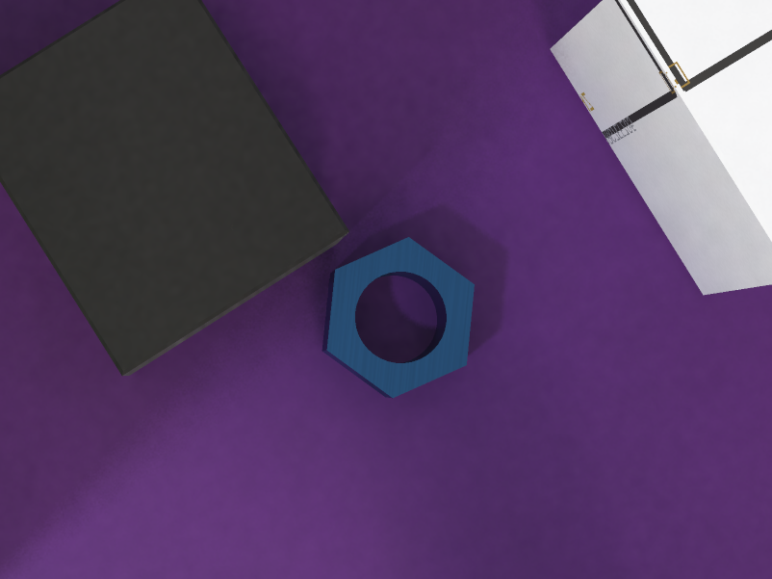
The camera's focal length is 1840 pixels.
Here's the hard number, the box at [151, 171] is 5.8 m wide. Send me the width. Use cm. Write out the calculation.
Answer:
5.8 m can't be right, so I'll go by the picture.
Depth ≈ 39.8 cm
Edge pixels: (38, 241), (264, 99)
Apparent span = √((264 - 38)² + (241 - 99)²) = 267 px
Physical span = depth · apparent span / focal length = 39.8 · 267 / 1840 = 5.8 cm
